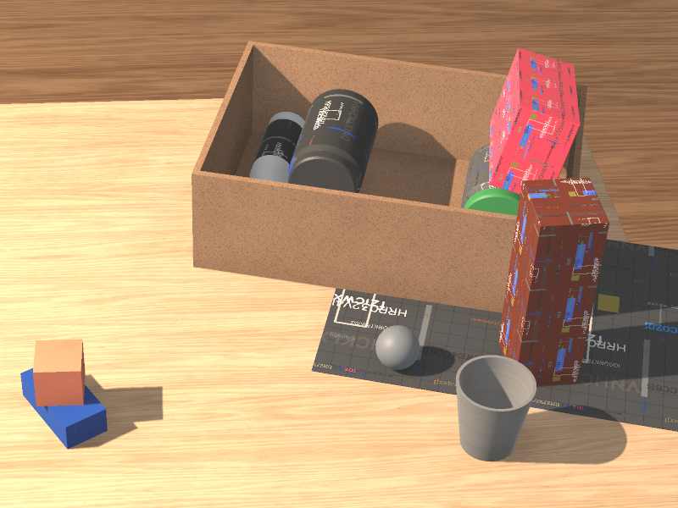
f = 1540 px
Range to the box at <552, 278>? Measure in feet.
Around 4.6 feet.
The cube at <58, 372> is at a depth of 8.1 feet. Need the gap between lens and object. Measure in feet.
8.1 feet.
